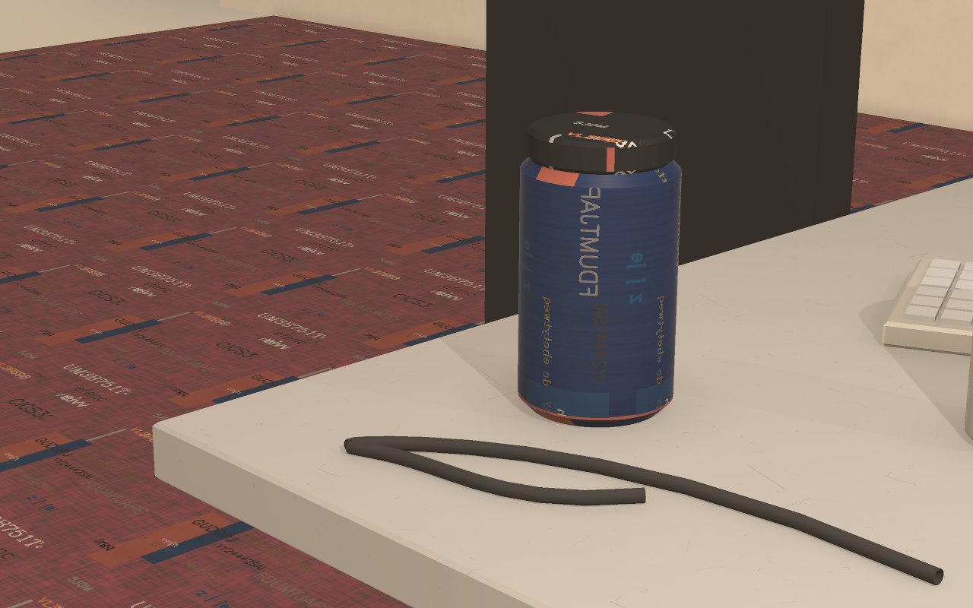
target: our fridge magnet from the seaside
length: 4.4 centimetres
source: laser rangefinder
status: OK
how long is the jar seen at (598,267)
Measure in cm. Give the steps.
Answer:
Distance from the camera ~ 89.7 cm
Endpoints: (596, 427), (602, 112)
Size in the image = sqrt((602 - 596)**2 + (427 - 112)**2) = 315 px
Focal length ~ 1890 px
Real size = distance from the camera * size in the image / focal length = 89.7 * 315 / 1890 = 14.9 cm
